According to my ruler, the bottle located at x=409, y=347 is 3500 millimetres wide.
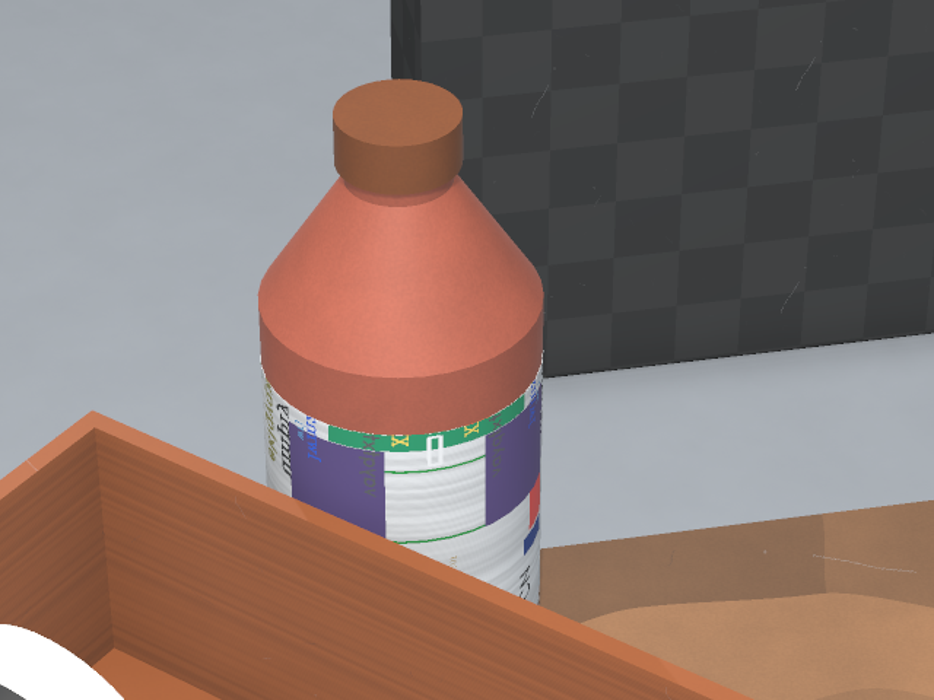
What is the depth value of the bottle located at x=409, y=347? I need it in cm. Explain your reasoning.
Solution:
3500 millimetres can't be right, so I'll go by the picture.
Actual size: about 6.7 cm
Endpoints: (259, 339), (541, 342)
Size in pixels = sqrt((541 - 259)^2 + (342 - 339)^2) = 282 px
Focal length: about 3120 px
Depth = focal length * actual size / size in pixels = 3120 * 6.7 / 282 = 74.1 cm
